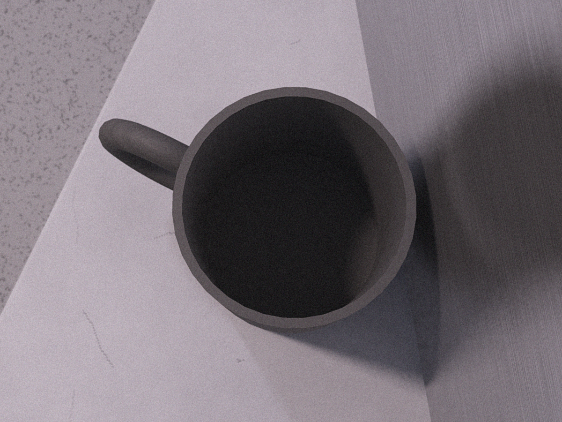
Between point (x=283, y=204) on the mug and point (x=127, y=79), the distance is 82 mm.
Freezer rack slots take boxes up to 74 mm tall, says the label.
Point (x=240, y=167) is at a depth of 348 mm.
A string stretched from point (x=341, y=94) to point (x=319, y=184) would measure 40 mm.
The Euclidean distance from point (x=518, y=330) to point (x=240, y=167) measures 171 mm.
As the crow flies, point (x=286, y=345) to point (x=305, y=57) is 117 mm.
